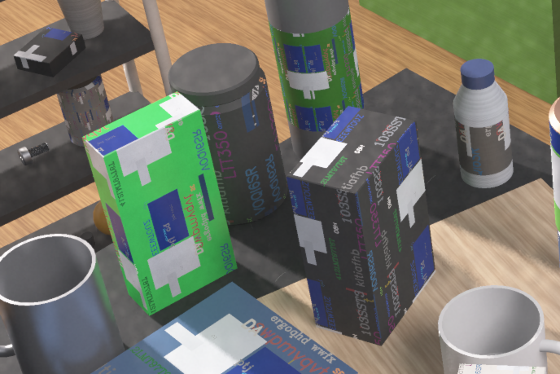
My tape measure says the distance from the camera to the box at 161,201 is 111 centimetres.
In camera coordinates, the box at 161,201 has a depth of 111 centimetres.
